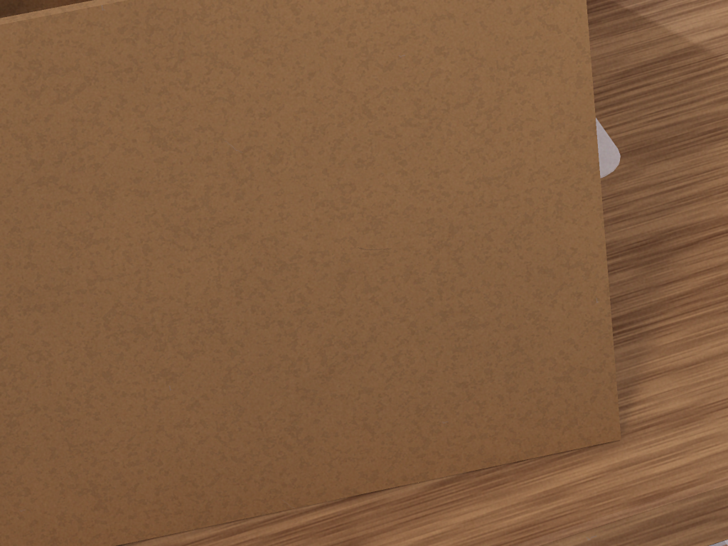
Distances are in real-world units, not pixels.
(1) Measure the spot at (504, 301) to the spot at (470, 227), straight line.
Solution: Going straight from the spot at (504, 301) to the spot at (470, 227) covers 3.5 cm.
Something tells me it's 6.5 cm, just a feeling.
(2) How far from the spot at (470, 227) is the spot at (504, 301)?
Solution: The distance from the spot at (504, 301) to the spot at (470, 227) is 3.5 cm.
